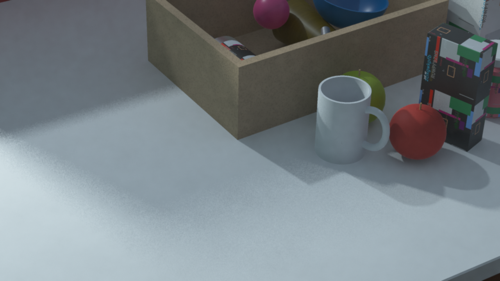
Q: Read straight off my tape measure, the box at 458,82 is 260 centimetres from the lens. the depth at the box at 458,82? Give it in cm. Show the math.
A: Depth ≈ 260.0 cm (given)
No estimate is needed, so the answer is 260.0 cm.
